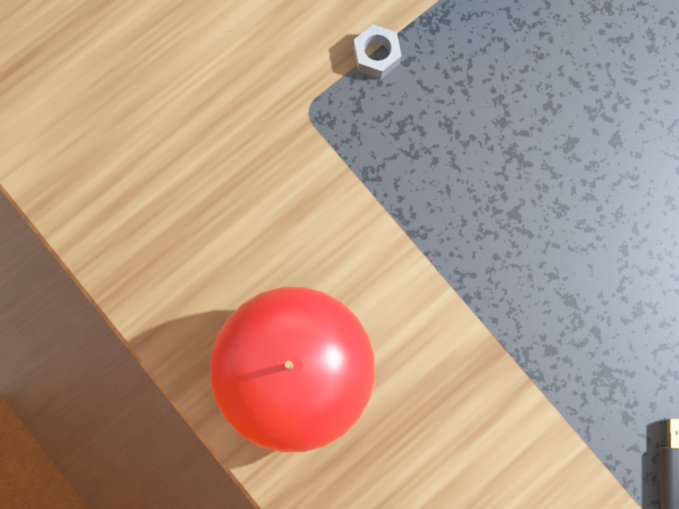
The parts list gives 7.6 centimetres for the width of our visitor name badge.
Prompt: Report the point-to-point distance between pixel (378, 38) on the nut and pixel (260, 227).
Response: about 10 centimetres

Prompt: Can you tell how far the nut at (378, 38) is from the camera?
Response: about 40 centimetres

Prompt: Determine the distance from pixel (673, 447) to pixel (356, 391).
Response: about 14 centimetres

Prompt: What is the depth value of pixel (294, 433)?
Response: about 32 centimetres

